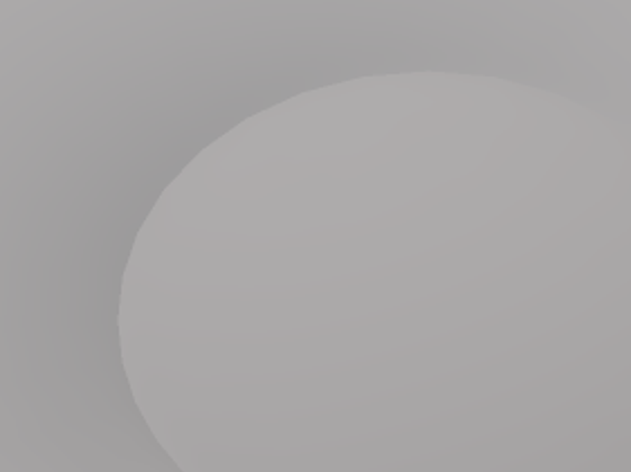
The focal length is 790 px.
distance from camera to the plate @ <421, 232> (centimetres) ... 15.5
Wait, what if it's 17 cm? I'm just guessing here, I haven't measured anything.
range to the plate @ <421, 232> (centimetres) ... 15.5
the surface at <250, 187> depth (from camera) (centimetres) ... 15.4
